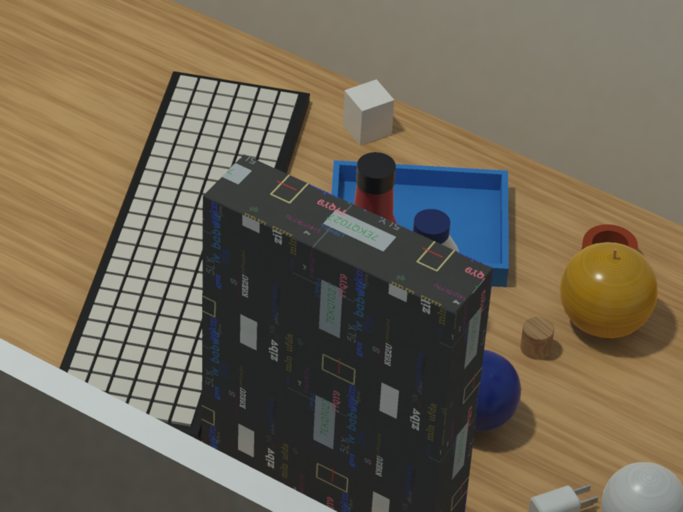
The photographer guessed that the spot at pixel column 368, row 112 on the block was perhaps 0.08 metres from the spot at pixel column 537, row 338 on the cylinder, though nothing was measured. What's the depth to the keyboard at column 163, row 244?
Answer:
About 2.19 metres
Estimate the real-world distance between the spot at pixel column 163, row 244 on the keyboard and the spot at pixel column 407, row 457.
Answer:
About 0.4 metres
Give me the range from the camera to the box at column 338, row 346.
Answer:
About 1.85 metres
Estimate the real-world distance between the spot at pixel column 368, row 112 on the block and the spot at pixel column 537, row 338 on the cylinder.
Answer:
About 0.3 metres
